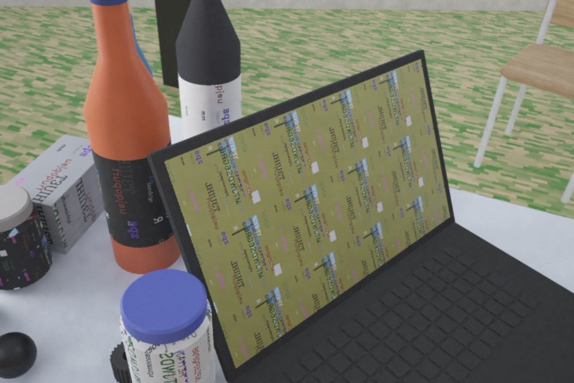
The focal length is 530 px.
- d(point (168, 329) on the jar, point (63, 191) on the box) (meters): 0.279
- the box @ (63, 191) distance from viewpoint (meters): 0.574
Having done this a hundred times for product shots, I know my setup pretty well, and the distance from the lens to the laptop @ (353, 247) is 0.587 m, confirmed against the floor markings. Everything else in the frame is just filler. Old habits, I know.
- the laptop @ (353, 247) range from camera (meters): 0.587
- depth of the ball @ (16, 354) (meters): 0.486
